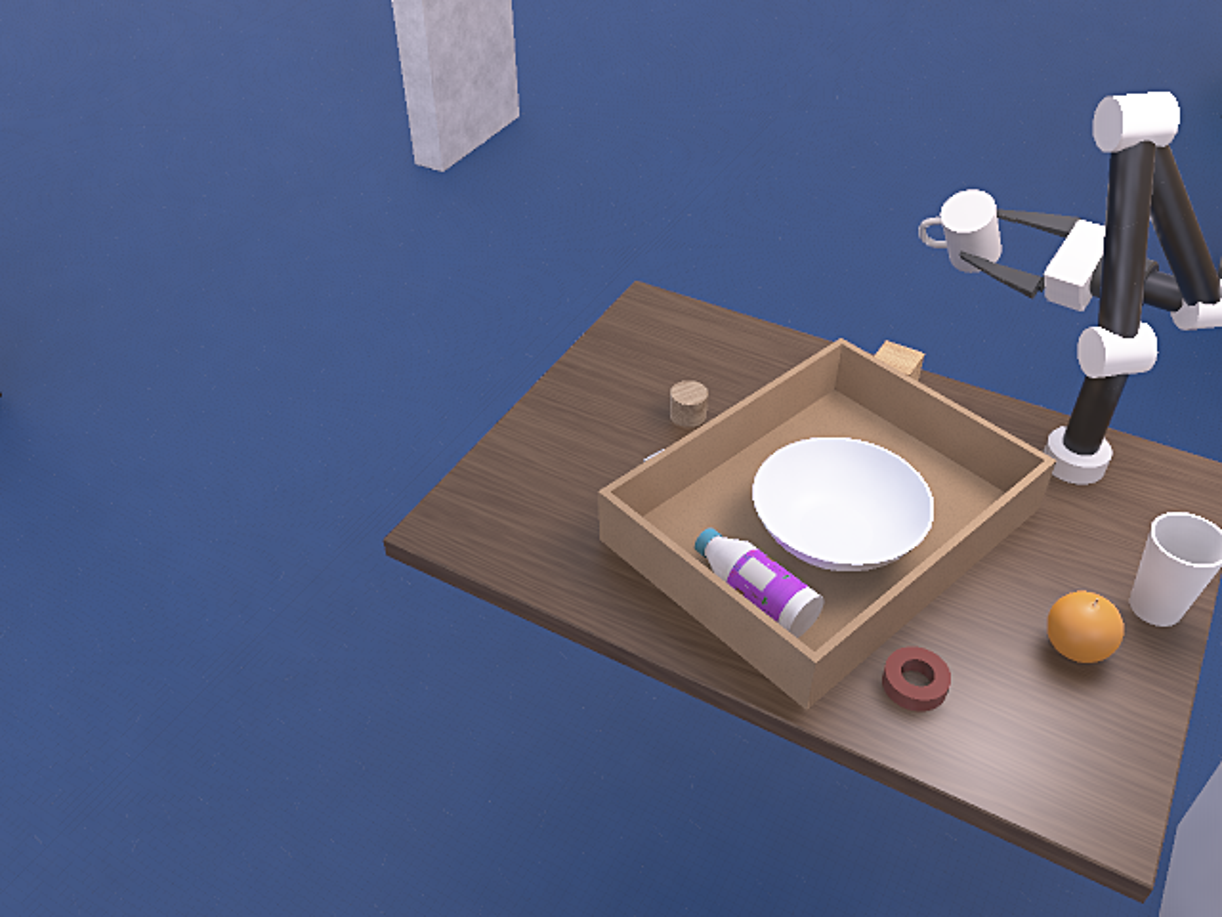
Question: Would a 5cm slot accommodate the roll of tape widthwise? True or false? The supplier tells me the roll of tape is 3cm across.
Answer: true

